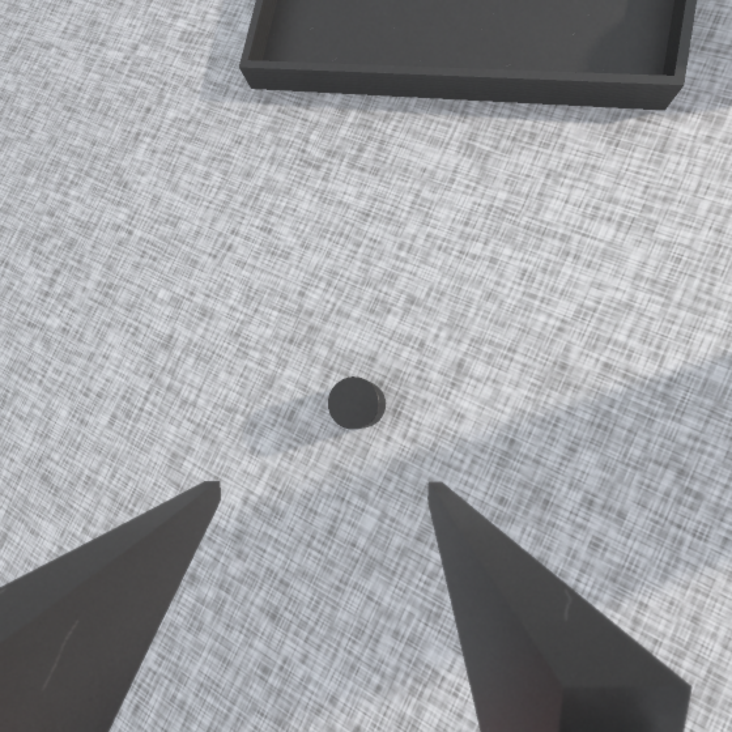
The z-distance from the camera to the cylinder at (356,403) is 20.7 centimetres.
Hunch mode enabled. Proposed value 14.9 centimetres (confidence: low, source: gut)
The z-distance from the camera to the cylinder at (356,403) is 20.7 centimetres.
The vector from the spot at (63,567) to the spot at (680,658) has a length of 26.5 centimetres.
